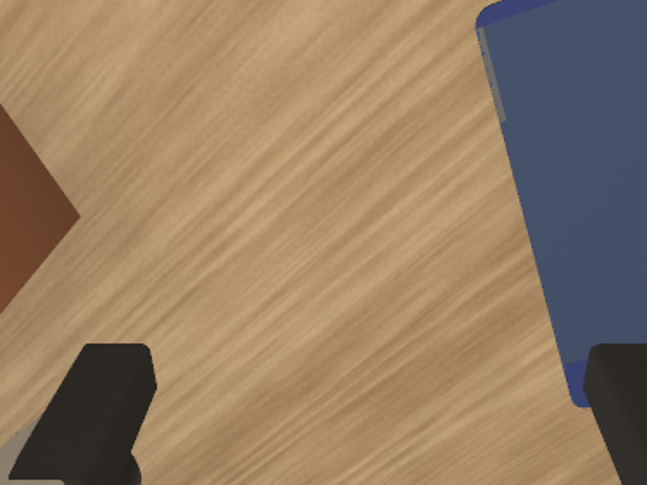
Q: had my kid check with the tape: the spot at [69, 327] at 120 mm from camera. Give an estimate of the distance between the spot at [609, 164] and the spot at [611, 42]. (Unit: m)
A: 0.018 meters
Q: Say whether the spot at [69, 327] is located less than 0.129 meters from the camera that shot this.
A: yep
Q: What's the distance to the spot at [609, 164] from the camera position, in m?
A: 0.101 meters
